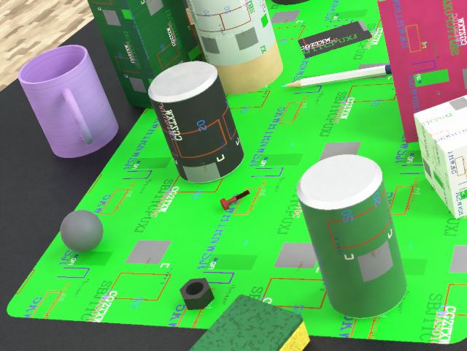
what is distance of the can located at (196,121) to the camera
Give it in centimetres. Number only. 89.4
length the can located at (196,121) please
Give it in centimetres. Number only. 12.6
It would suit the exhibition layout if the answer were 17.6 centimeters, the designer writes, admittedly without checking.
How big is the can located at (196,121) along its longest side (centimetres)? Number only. 12.6
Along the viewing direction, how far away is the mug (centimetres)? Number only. 99.4
